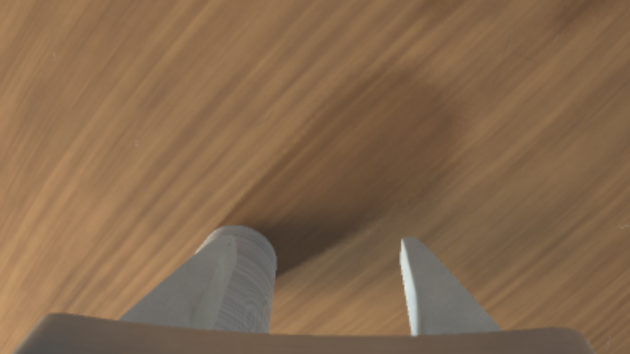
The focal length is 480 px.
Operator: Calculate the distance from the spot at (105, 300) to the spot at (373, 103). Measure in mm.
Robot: 228 mm
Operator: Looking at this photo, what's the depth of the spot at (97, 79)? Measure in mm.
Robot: 253 mm
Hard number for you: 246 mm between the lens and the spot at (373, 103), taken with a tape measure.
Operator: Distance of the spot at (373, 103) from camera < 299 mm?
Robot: Yes
